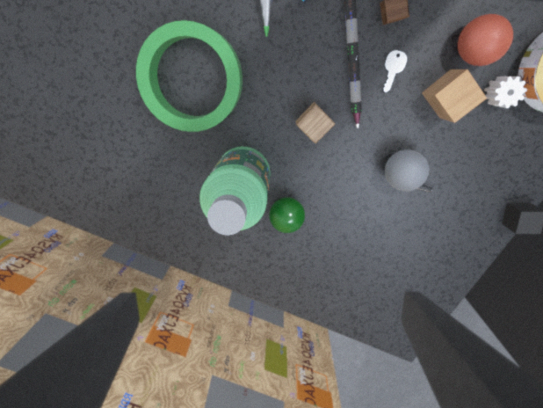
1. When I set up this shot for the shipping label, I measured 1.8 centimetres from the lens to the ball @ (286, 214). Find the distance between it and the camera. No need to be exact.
1.8 centimetres can't be right. It looks like about 37 centimetres.
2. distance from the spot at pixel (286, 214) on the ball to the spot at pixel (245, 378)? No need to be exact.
36 centimetres
